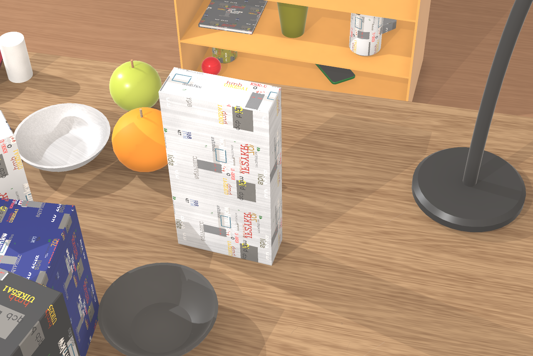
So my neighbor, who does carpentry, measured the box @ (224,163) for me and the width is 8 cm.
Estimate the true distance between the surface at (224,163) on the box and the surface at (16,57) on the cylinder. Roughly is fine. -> It comes to 30 cm.
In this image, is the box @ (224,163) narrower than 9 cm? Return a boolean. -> true
